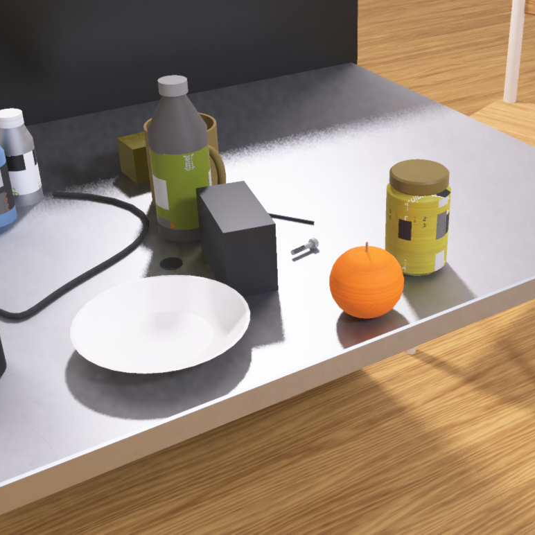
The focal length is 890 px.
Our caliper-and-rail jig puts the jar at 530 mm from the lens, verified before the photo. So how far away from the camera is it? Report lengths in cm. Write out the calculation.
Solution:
Distance from the camera ~ 53.0 cm, as given
Answer: 53.0 cm
